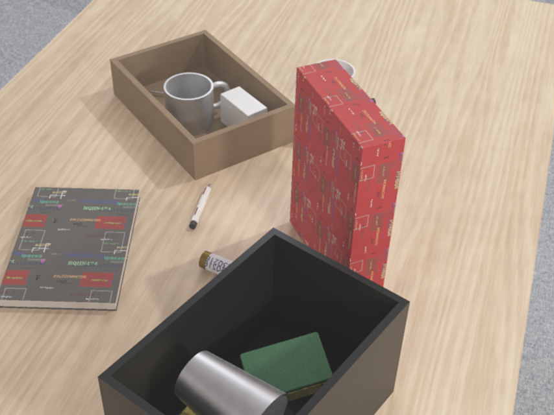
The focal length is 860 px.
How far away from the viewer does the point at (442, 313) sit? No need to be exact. about 121cm
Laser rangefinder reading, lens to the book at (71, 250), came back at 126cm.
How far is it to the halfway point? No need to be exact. 63cm
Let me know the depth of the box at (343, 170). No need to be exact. about 110cm
